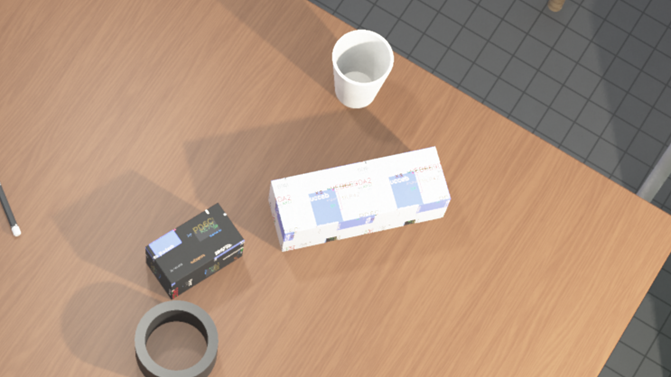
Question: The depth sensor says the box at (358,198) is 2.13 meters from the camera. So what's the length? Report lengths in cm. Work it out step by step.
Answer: Distance = 213.0 cm (from the question)
Edges: (273, 217), (444, 180)
Apparent size = √((444 - 273)² + (217 - 180)²) = 175 px
Focal length ≈ 1820 px
Physical size = distance × apparent size / focal length = 213.0 × 175 / 1820 = 20.5 cm
